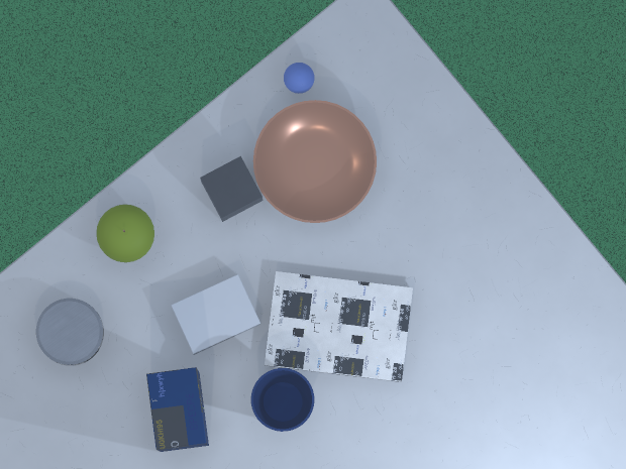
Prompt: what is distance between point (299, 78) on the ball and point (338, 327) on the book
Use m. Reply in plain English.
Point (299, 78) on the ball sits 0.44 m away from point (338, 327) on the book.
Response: I'll go with the given 0.44 m.

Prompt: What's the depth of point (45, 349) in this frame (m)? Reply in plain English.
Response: That's 6.38 m.

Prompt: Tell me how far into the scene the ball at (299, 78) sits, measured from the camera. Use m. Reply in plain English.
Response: It's 6.41 m away.

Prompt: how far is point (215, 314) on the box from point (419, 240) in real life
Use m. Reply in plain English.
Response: 0.38 m

